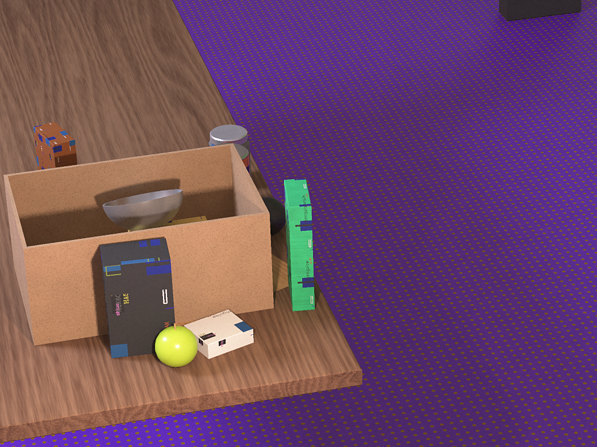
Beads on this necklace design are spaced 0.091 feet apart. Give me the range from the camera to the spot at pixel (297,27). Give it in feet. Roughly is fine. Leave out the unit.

20

